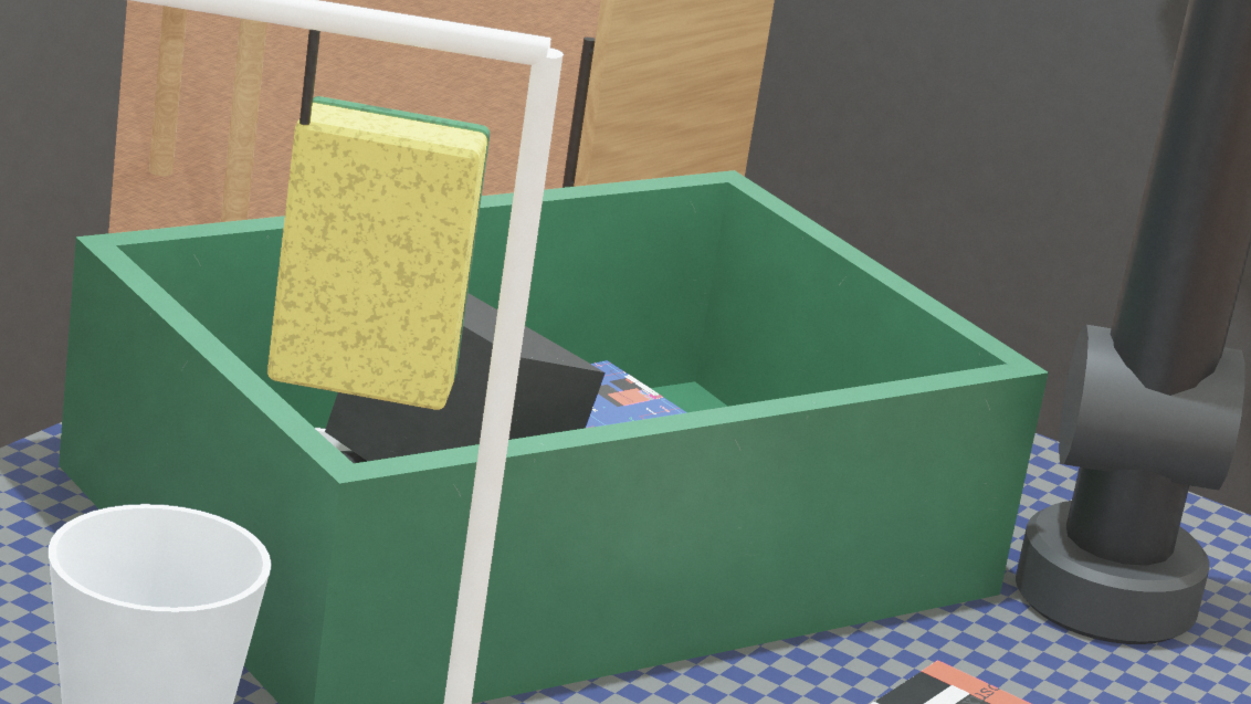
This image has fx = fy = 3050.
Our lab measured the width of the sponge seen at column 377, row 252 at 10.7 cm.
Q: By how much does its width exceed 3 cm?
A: 7.7 cm
